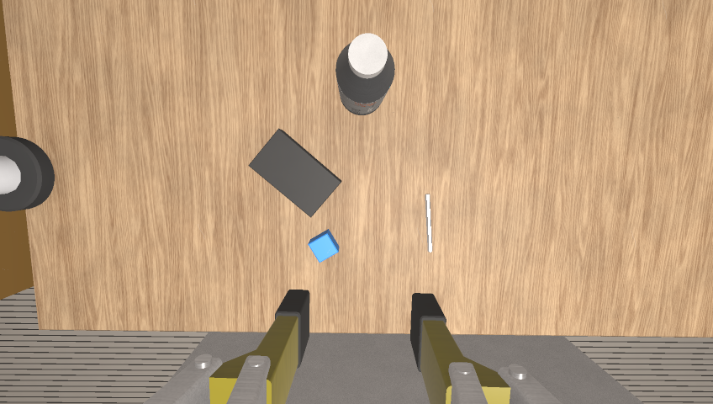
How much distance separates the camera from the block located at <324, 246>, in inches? 15.9 in.
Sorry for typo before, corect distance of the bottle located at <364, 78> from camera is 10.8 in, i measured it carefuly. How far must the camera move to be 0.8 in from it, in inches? 10 in.
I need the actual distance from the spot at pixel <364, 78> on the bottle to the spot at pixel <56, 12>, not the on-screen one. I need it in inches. 15.6 in.
